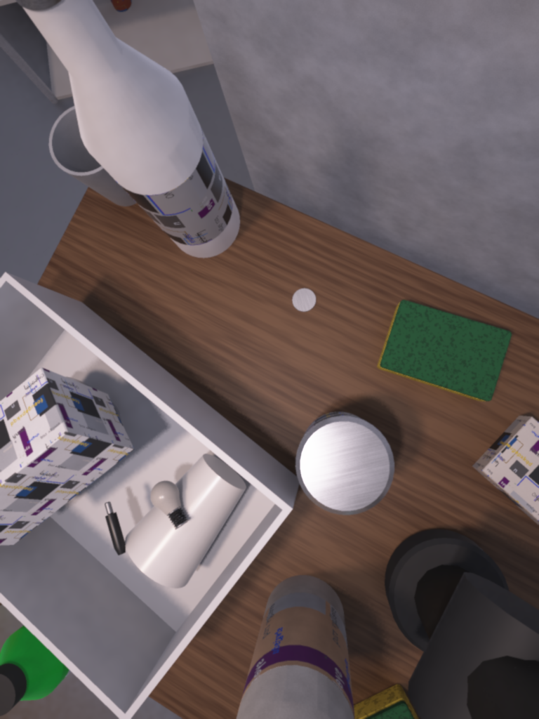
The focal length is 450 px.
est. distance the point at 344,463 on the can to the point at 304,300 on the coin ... 18.7 centimeters.
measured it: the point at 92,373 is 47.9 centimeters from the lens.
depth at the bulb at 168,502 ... 37.8 centimeters.
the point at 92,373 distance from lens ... 47.9 centimeters.
